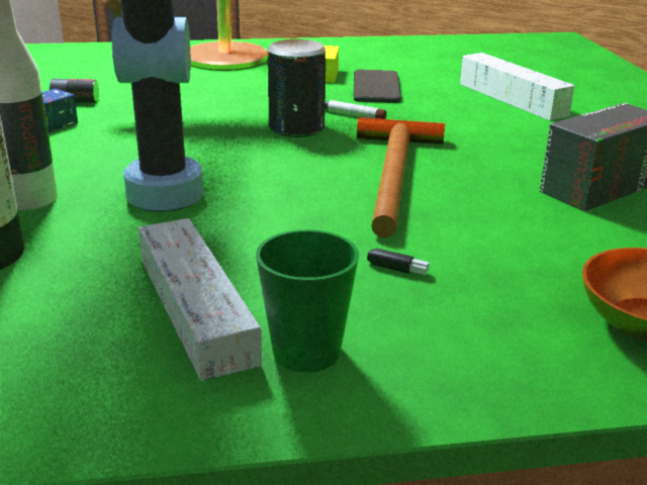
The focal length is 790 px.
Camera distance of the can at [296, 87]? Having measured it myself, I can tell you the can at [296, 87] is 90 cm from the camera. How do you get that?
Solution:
Distance = 90.0 cm (as stated)
No estimate is needed, so the answer is 90.0 cm.
